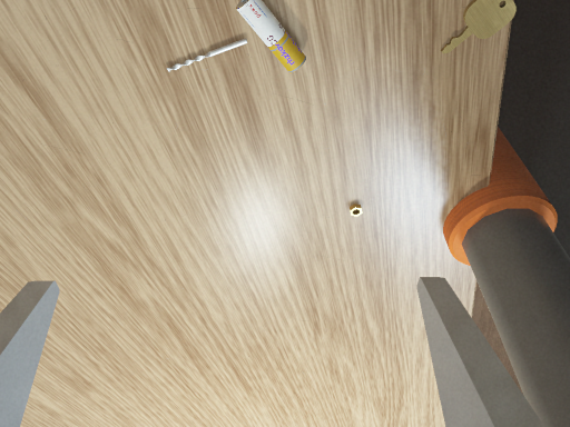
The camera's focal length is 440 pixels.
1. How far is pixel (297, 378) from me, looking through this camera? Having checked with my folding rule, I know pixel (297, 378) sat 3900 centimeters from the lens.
3900 centimeters can't be right. It looks like about 59.6 centimeters.
